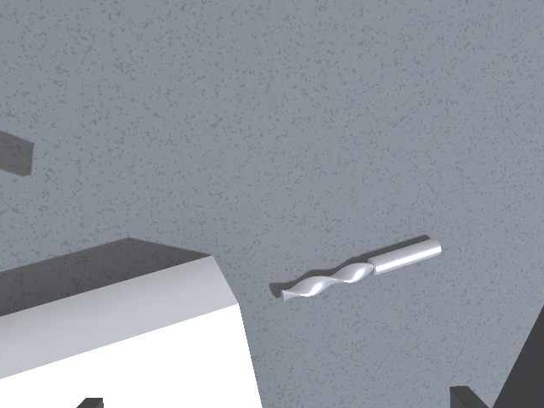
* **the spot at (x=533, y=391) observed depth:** 61.7 centimeters
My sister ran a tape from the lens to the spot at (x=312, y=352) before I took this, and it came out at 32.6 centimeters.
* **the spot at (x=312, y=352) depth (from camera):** 32.6 centimeters
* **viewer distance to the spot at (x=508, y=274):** 35.9 centimeters
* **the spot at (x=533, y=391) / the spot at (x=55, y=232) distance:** 59.3 centimeters
